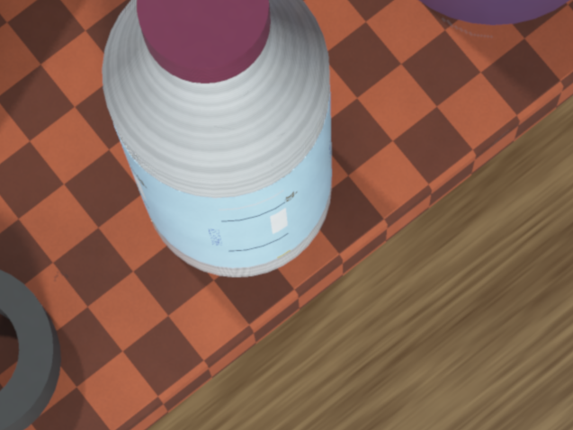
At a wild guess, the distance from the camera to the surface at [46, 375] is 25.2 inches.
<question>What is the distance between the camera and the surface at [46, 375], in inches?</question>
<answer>25.9</answer>
